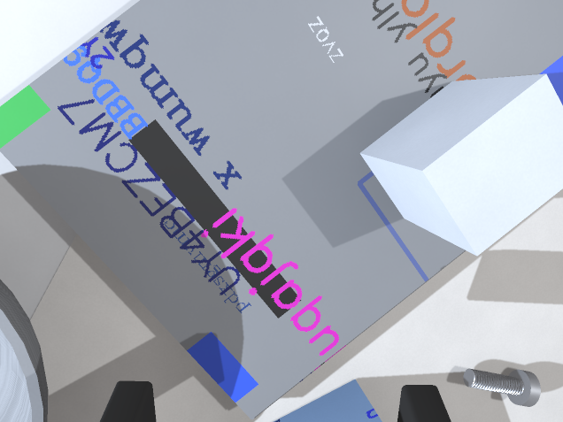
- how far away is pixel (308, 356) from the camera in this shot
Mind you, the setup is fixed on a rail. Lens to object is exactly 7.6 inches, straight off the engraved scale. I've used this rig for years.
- 7.6 inches
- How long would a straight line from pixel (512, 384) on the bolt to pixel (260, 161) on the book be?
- 5.9 inches
